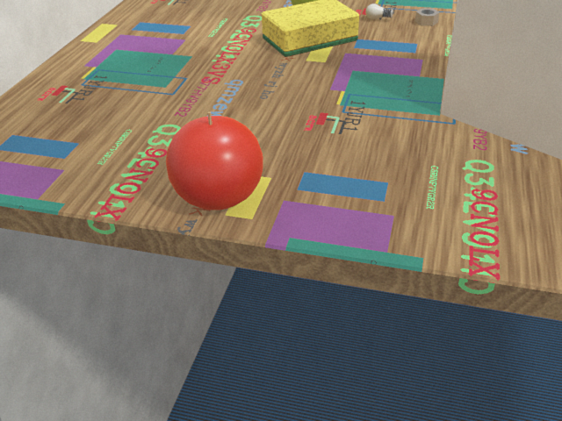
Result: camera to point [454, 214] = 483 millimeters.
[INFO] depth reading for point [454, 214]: 483 millimeters
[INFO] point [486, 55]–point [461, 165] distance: 101 millimeters
